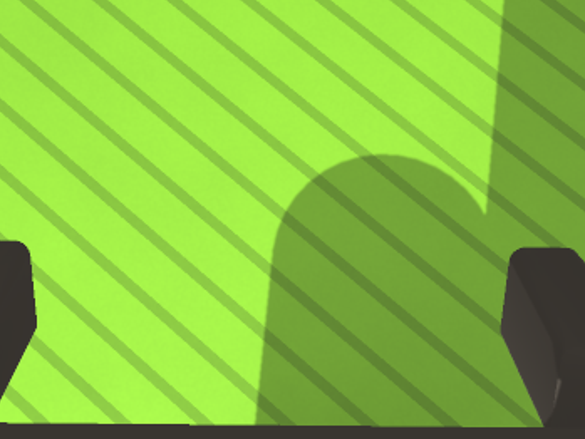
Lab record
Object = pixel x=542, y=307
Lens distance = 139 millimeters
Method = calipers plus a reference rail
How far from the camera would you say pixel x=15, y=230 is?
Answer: 210 millimeters.
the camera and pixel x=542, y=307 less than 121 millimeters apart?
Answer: No.
